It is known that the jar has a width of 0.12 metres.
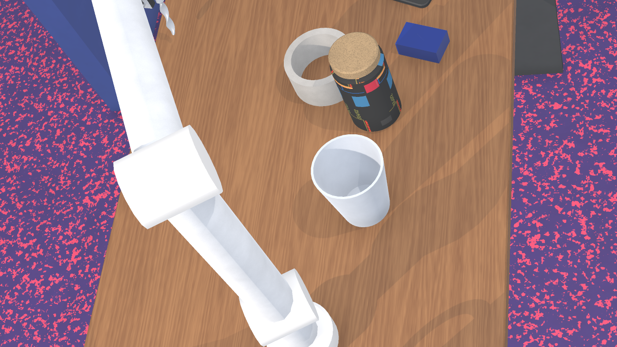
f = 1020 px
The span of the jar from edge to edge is 0.12 metres.
